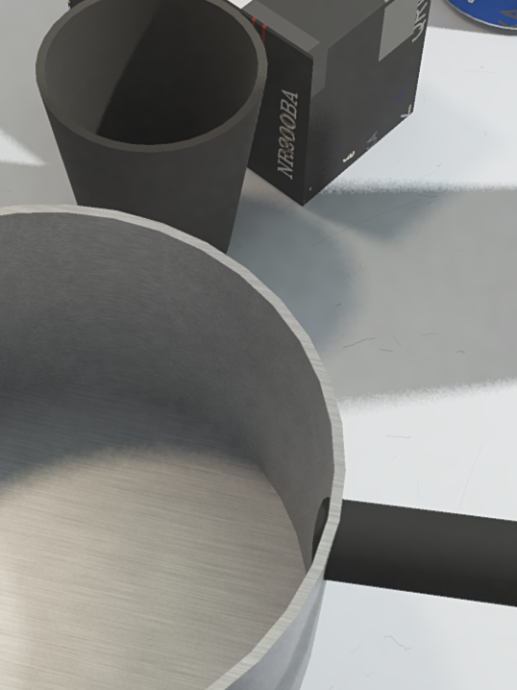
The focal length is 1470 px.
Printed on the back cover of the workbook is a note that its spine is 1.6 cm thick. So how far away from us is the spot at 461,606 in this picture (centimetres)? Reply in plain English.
The depth of the spot at 461,606 is 47.1 cm.

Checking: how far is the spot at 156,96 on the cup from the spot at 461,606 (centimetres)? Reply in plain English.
From the spot at 156,96 on the cup to the spot at 461,606 it is 21.1 cm.

